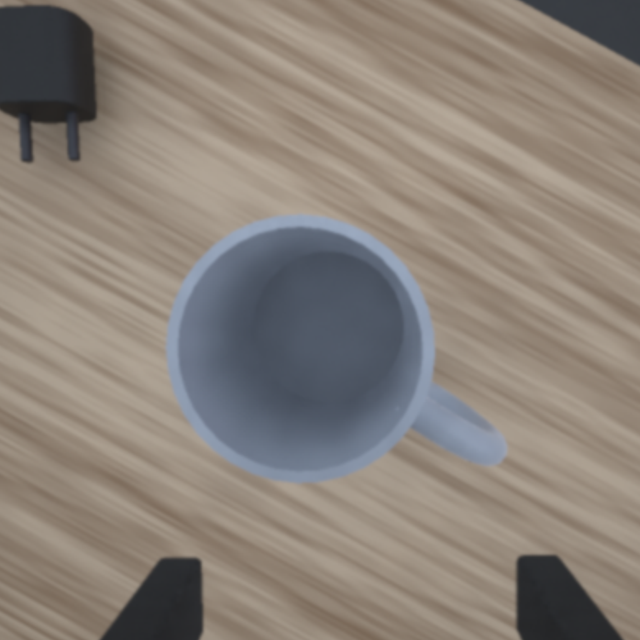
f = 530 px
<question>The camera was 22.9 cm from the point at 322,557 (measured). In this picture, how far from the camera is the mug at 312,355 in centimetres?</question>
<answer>22.1 cm.</answer>
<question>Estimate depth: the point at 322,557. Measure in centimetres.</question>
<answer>22.9 cm.</answer>
